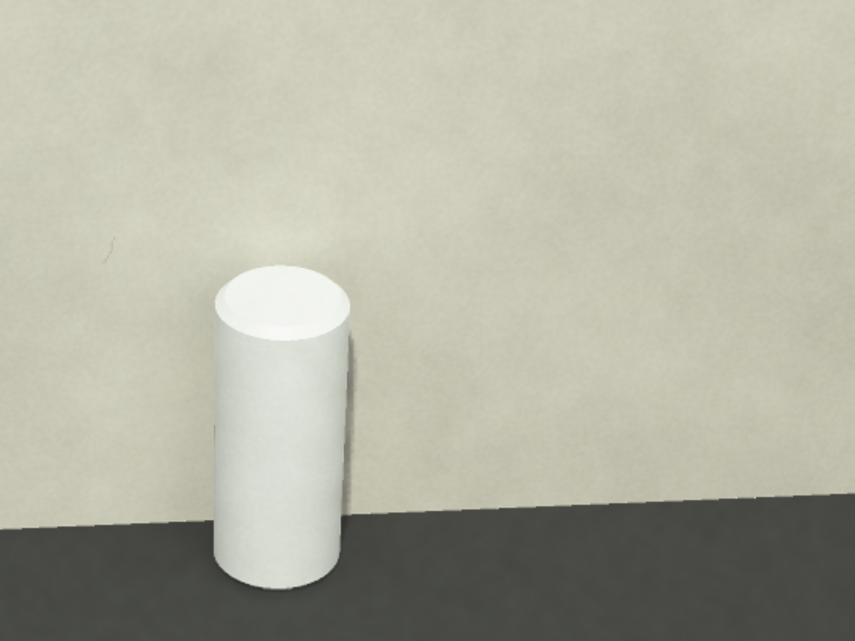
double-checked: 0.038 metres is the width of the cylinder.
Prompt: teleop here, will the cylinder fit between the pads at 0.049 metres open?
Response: yes

